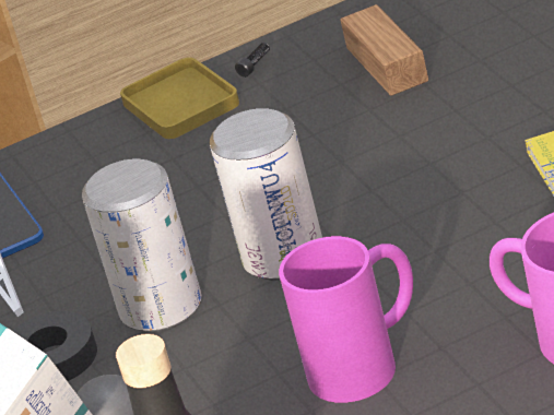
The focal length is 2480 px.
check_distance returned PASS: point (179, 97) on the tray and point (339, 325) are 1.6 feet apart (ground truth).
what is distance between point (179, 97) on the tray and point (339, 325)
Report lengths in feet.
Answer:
The stated value is 1.6 feet.
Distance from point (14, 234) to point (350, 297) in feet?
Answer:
Straight line: 1.4 feet.
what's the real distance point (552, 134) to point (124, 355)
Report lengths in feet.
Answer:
Straight line: 2 feet.
